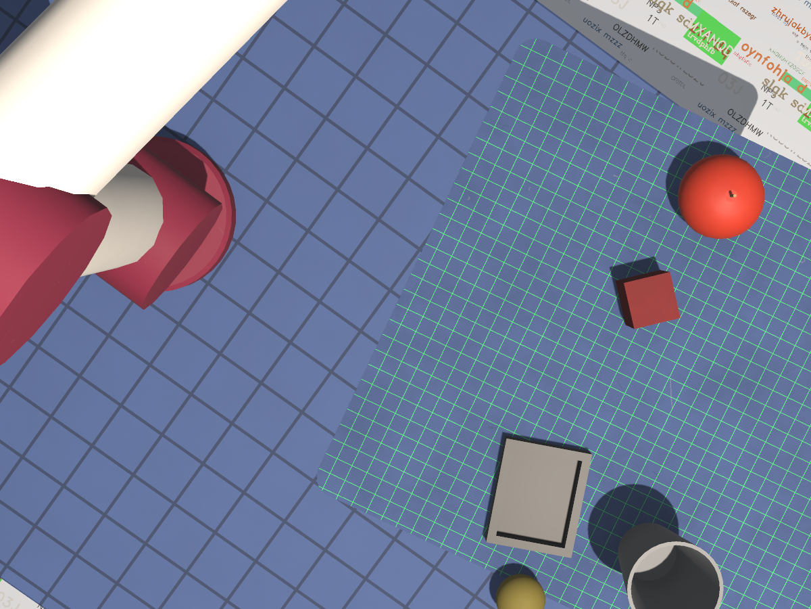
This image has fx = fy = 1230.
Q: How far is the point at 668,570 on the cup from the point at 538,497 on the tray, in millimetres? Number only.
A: 132
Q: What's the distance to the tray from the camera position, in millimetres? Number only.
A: 1075
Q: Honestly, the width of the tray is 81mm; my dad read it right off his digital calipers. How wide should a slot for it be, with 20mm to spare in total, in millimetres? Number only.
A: 101
